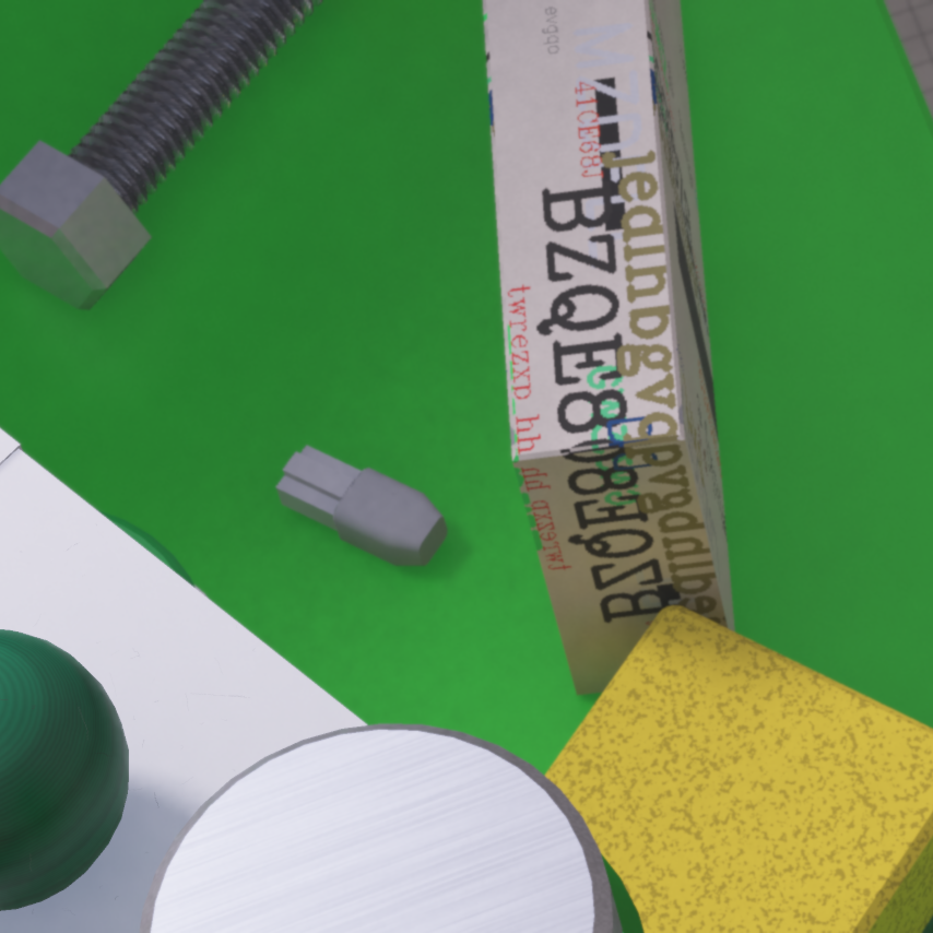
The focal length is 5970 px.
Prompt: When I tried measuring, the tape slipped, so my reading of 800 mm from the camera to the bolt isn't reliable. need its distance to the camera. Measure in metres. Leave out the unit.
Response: 1.27

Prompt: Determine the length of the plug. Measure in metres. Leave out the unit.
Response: 0.04

